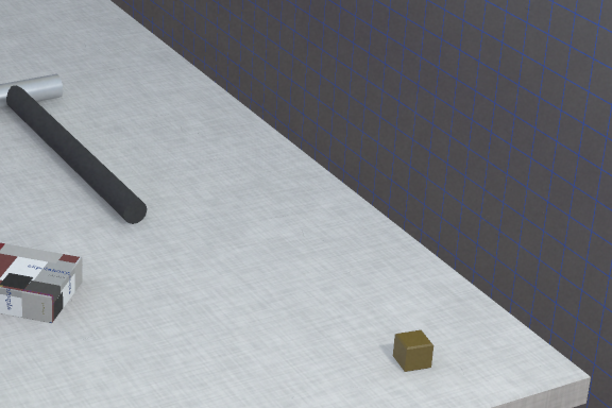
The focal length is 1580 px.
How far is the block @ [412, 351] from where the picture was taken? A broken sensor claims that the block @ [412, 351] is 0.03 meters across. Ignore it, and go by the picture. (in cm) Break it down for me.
Actual span ≈ 3.2 cm
Opposite edges: (393, 351), (432, 351)
Span in pixels = 432 - 393 = 39 px
Distance = focal length · actual span / span in pixels = 1580 · 3.2 / 39 = 129.6 cm
